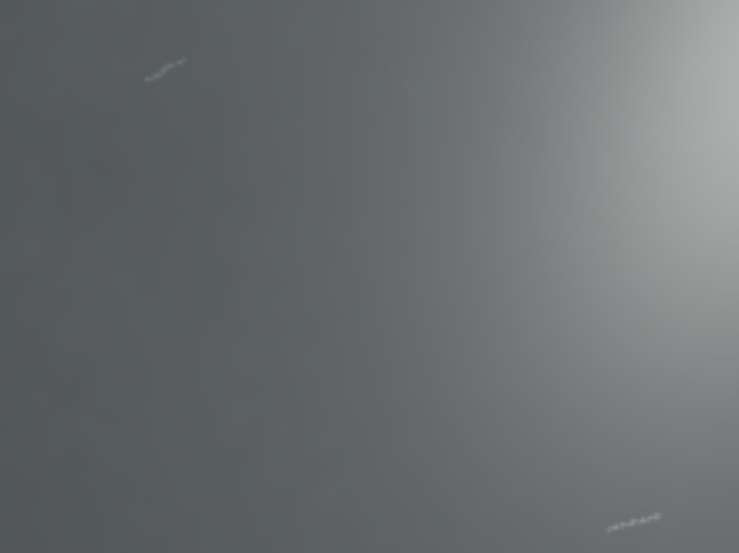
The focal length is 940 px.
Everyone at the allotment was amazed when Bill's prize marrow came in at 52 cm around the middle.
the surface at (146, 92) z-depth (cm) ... 26.3
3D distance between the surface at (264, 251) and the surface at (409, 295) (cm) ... 3.6
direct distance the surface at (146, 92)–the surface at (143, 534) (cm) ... 13
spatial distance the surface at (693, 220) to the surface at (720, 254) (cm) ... 1.2
